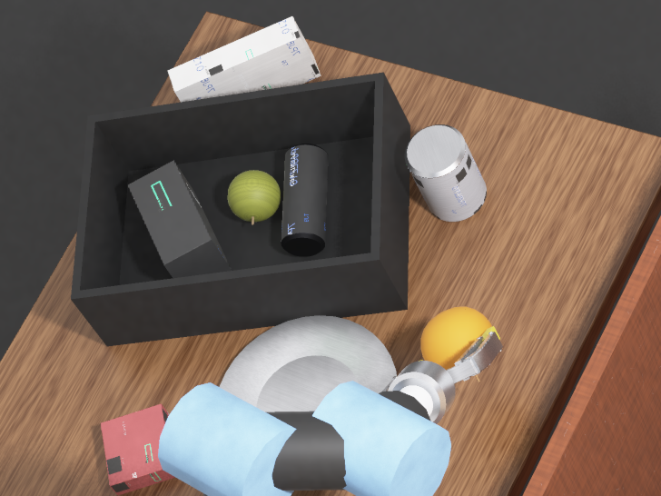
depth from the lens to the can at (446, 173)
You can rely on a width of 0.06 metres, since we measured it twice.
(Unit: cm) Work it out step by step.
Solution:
Actual span = 6.0 cm (as stated)
Edge pixels: (418, 186), (473, 159)
Apparent span = sqrt((473 - 418)^2 + (186 - 159)^2) = 61 px
Focal length ≈ 2660 px
Distance = focal length * actual span / apparent span = 2660 * 6.0 / 61 = 261.6 cm
